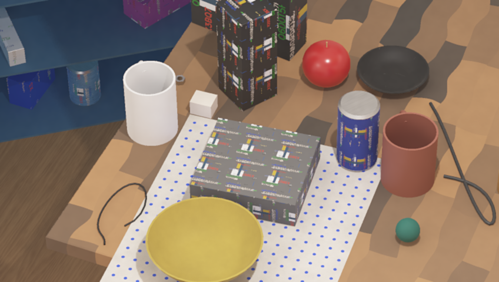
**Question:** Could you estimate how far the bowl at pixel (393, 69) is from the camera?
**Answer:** Approximately 3.16 m

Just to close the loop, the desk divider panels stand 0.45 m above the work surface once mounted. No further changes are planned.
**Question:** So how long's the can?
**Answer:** Approximately 0.13 m

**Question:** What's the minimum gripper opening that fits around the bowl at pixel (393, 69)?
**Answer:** Approximately 0.12 m

